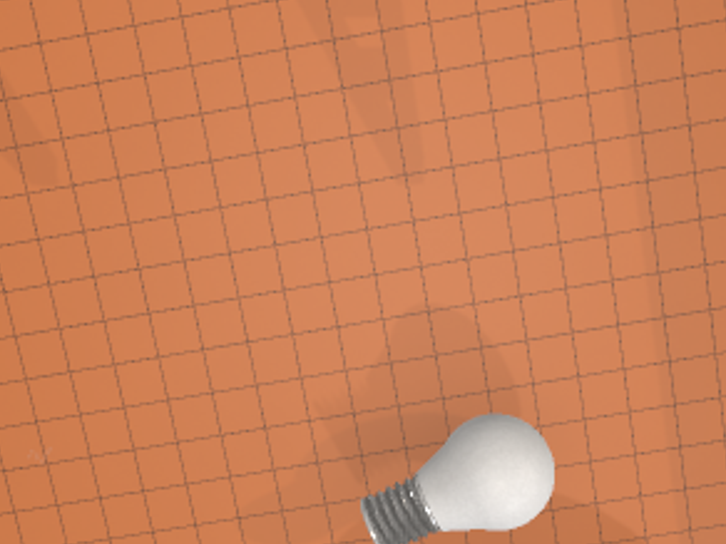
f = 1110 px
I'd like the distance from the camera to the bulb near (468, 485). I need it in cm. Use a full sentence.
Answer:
The depth of the bulb near (468, 485) is 19.6cm.
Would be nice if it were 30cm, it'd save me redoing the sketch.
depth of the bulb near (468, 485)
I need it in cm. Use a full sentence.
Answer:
The camera depth at the bulb near (468, 485) is 19.6cm.
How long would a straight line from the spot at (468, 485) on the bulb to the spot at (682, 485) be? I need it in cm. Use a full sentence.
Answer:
The vector from the spot at (468, 485) on the bulb to the spot at (682, 485) has a length of 4.8cm.
